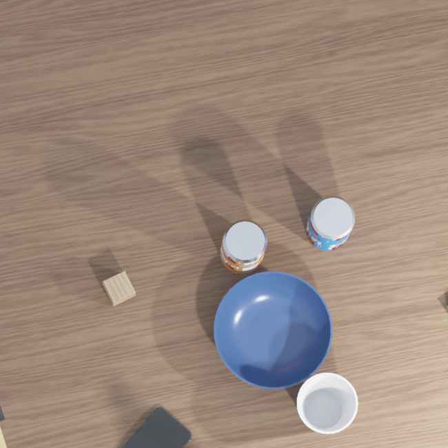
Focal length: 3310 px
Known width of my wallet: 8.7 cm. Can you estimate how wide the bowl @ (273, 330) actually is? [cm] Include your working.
Distance ≈ 499.3 cm
Endpoints: (214, 330), (332, 330)
Size in pixels = 332 − 214 = 118 px
True size = distance × size in pixels / focal length = 499.3 × 118 / 3310 = 17.8 cm
